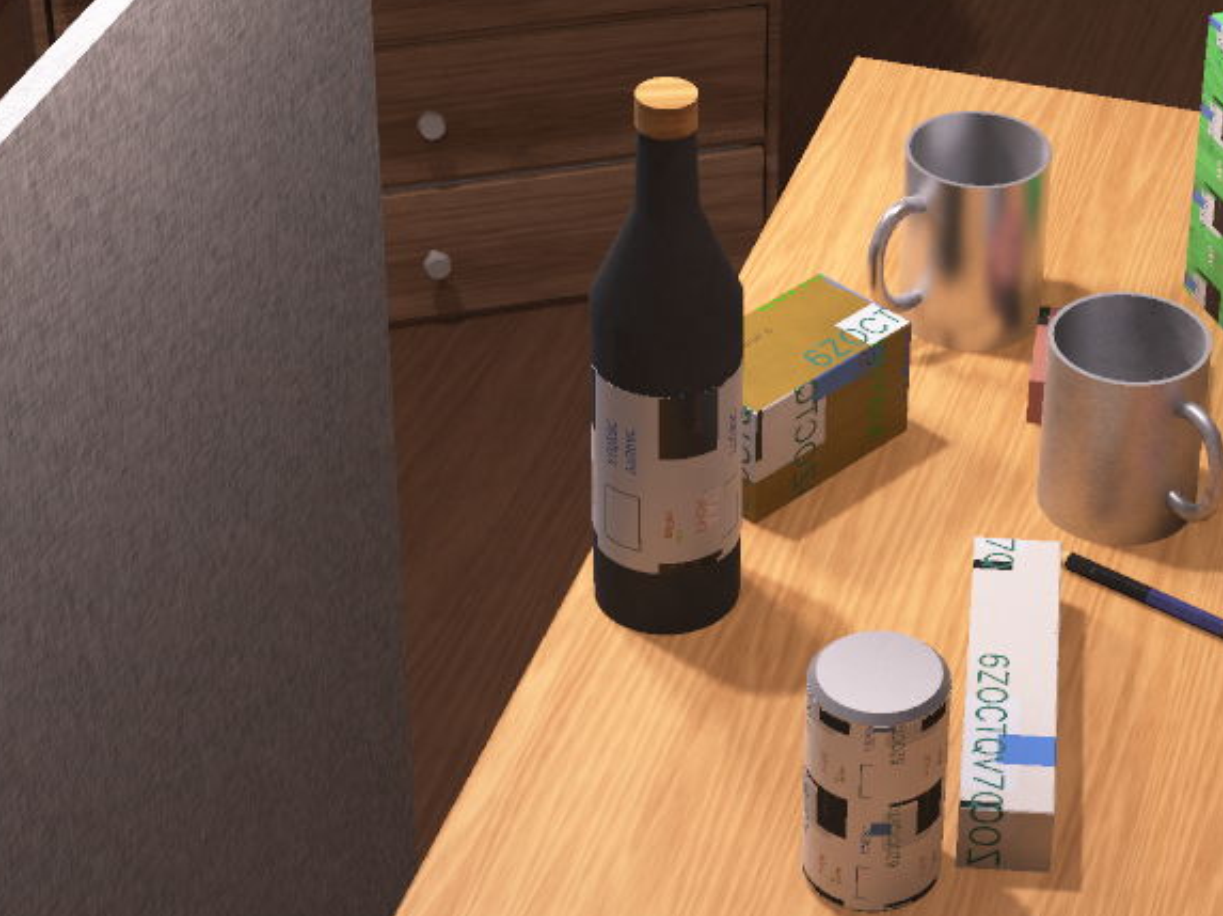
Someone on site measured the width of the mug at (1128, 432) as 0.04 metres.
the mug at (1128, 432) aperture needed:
0.04 metres
